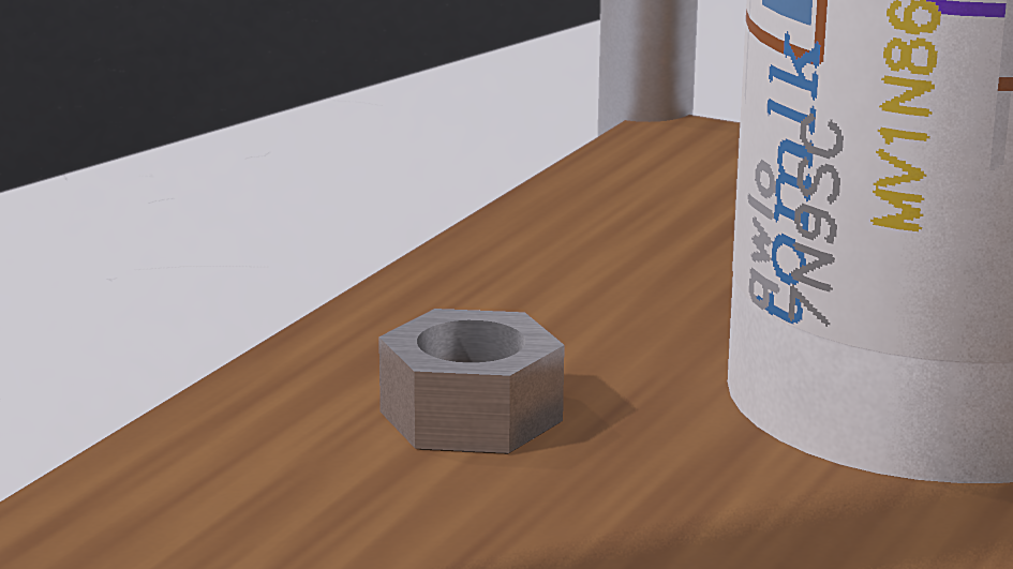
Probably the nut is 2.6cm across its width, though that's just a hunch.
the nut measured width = 2.2cm
